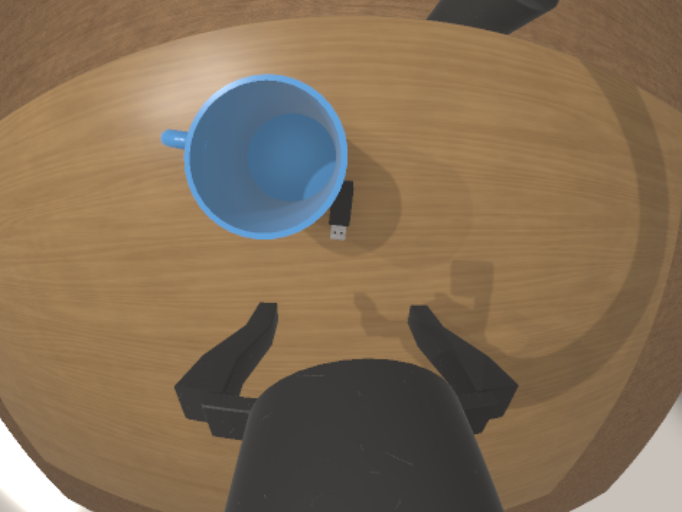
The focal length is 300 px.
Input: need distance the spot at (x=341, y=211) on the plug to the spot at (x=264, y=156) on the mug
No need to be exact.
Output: 3 in
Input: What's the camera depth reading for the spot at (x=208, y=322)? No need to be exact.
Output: 11 in
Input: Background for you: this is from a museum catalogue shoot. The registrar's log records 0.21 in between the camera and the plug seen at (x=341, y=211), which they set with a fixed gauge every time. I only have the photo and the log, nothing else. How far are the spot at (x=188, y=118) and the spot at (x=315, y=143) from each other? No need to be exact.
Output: 4 in
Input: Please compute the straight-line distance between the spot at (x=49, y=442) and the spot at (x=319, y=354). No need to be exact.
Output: 31 in
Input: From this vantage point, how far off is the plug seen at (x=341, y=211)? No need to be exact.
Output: I think there's been a mix-up: it looks like 9 in, not 0.21 in.
